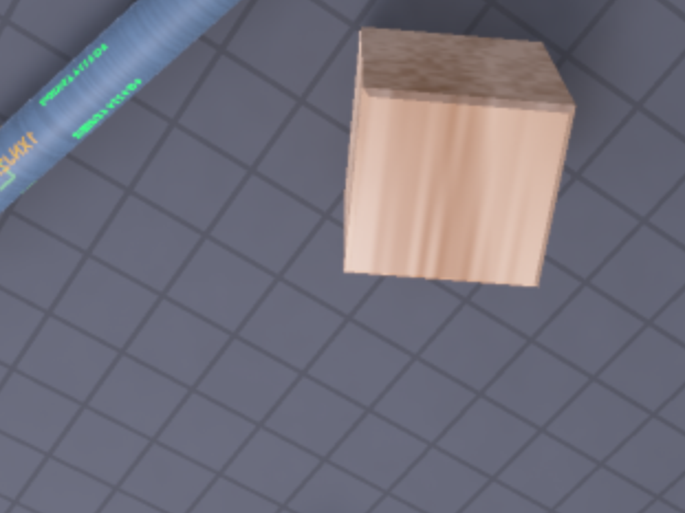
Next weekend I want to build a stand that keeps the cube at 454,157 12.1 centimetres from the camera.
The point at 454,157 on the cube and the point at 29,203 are 10.2 centimetres apart.
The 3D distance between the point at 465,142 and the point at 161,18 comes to 6.3 centimetres.
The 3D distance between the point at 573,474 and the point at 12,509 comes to 15 centimetres.
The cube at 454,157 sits 17.6 centimetres from the camera.
